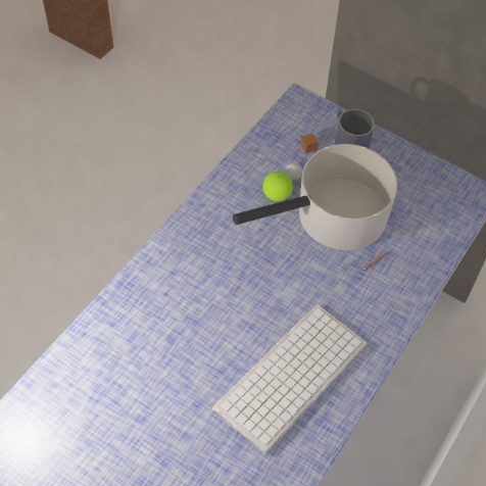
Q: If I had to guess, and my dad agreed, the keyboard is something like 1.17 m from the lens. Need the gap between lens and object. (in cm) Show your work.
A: Actual size ≈ 30.0 cm
Edges: (238, 431), (340, 321)
Size in the image = √((340 - 238)² + (431 - 321)²) = 150 px
Focal length ≈ 860 px
Depth = focal length × actual size / size in the image = 860 × 30.0 / 150 = 172.0 cm
